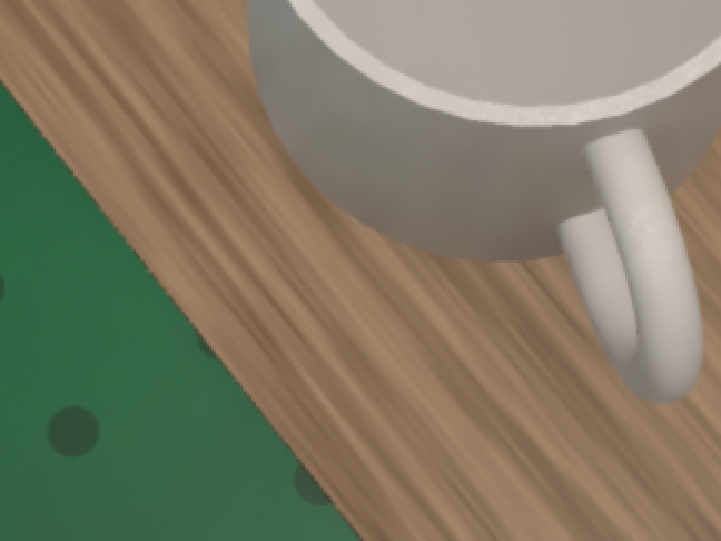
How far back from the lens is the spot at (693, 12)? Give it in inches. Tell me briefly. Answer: The camera is separated from the spot at (693, 12) by 19.7 in.
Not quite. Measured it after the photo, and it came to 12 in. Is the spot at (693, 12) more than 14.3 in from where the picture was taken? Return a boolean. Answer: False
